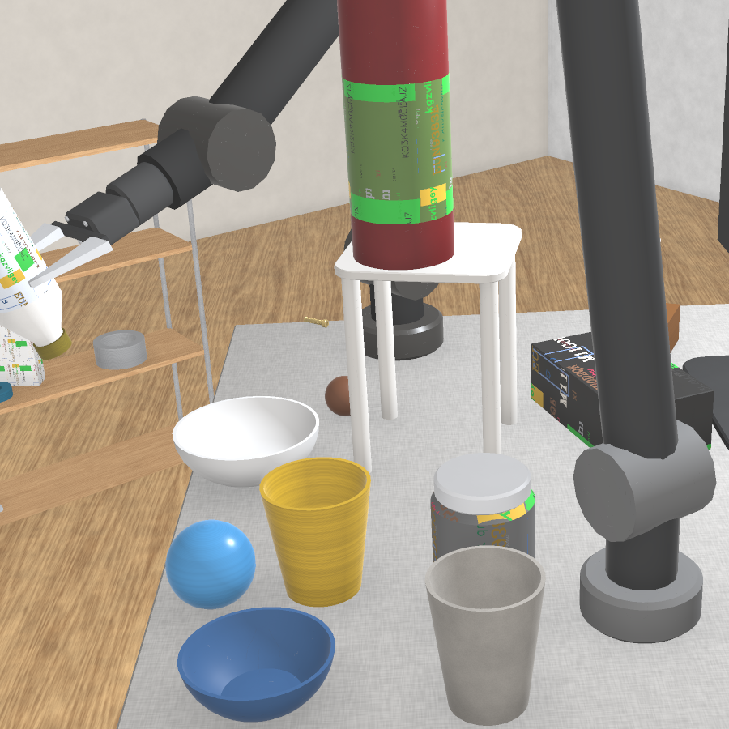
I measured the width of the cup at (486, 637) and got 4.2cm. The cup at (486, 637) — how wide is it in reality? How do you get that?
Real span ≈ 4.2 cm (as stated)
There's nothing to calculate: the width is 4.2 cm.
